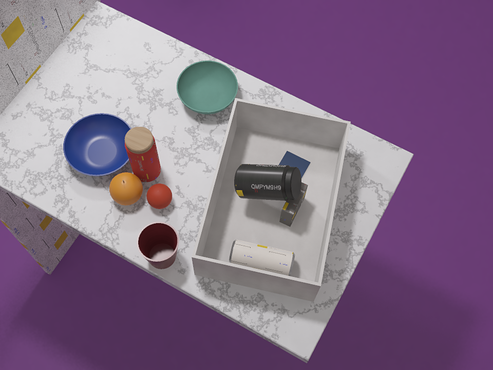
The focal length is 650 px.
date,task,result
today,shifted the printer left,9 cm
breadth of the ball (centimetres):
5
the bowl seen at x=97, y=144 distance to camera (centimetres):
151
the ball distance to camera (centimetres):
141
